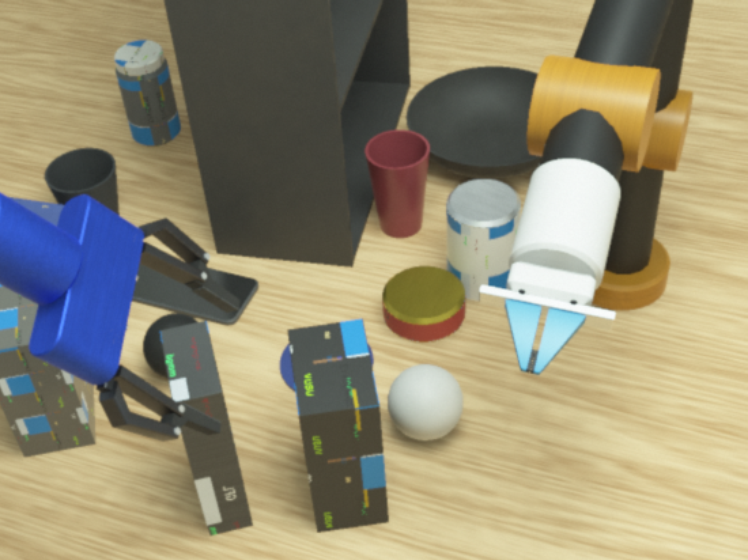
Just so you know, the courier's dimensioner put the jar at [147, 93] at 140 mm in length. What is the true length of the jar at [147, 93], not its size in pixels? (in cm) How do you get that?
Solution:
Physical size = 14.0 cm (as stated)
Answer: 14.0 cm
